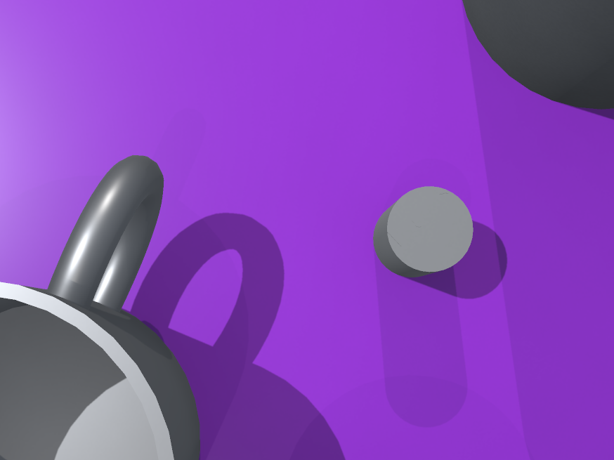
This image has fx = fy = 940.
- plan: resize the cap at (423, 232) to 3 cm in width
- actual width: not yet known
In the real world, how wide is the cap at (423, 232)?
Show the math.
Distance from the camera ≈ 23.5 cm
Edge pixels: (411, 191), (433, 271)
Size in pixels = √((433 - 411)² + (271 - 191)²) = 83 px
True size = distance from the camera × size in pixels / focal length = 23.5 × 83 / 940 = 2.1 cm
